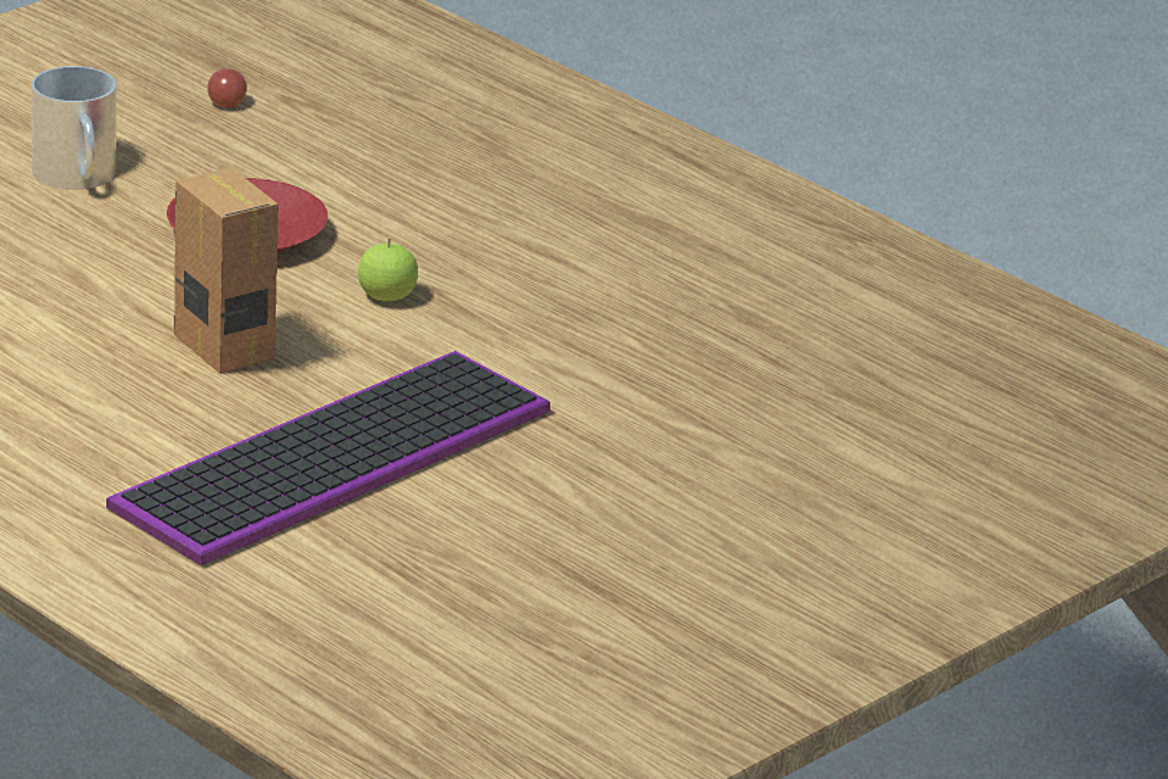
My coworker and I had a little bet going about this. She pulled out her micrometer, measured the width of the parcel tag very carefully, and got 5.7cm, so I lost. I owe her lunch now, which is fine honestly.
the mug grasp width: 9cm
